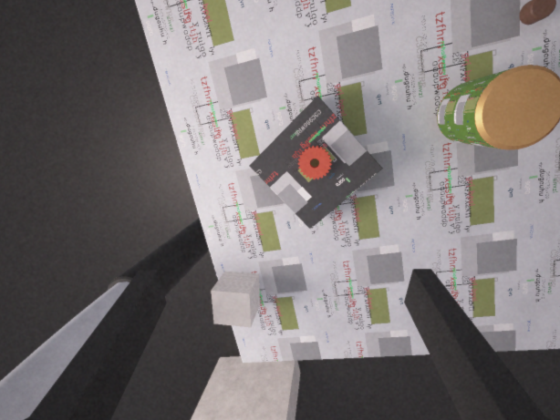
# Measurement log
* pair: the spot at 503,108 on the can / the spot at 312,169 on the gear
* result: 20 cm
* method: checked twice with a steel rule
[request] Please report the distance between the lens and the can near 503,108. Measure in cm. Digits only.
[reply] 26.5
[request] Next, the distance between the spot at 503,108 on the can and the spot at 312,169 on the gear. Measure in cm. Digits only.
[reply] 20
